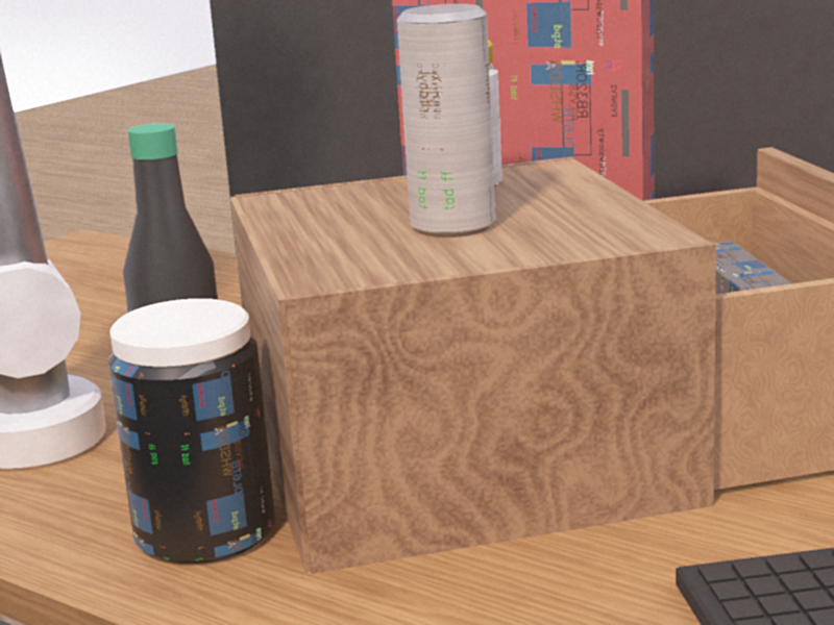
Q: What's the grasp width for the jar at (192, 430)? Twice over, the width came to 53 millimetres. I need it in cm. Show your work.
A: Actual span = 5.3 cm (from the question)
There's nothing to calculate: the width is 5.3 cm.
